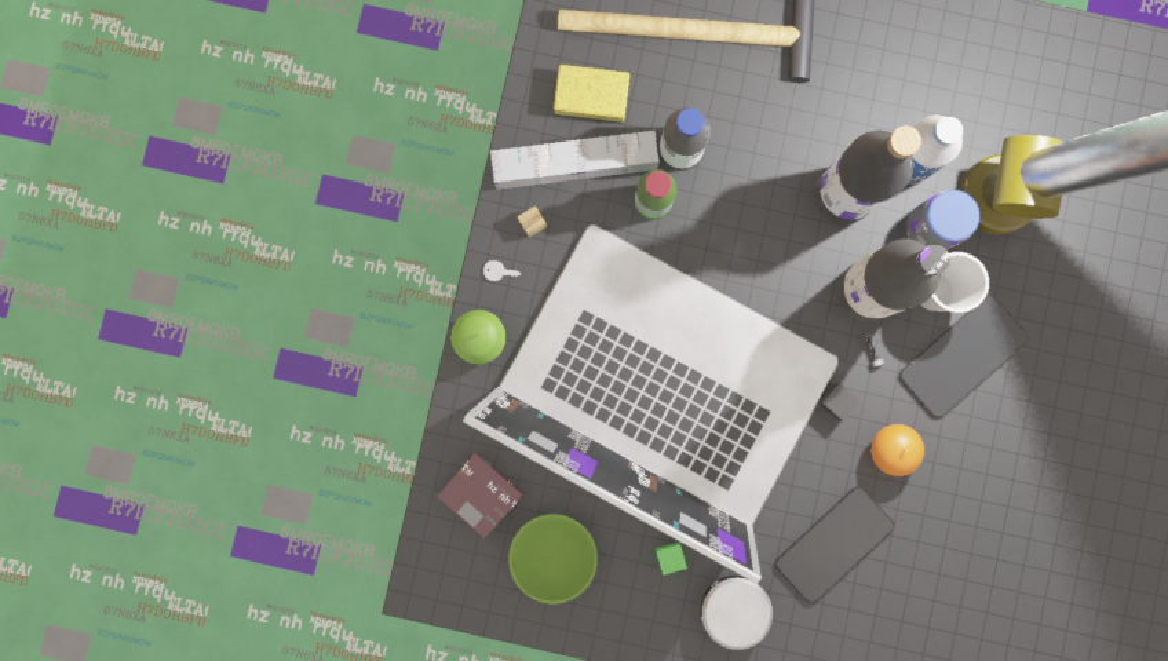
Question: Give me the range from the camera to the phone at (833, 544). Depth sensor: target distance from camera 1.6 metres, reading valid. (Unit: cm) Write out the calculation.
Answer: Depth ~ 160.0 cm (given)
So the depth is 160.0 cm.
